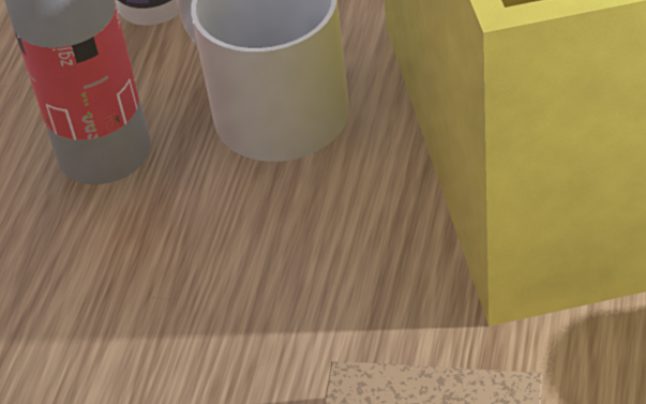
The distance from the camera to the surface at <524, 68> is 69.2 cm.
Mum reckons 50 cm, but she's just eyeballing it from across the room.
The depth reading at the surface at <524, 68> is 69.2 cm.
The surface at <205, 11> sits 91.8 cm from the camera.
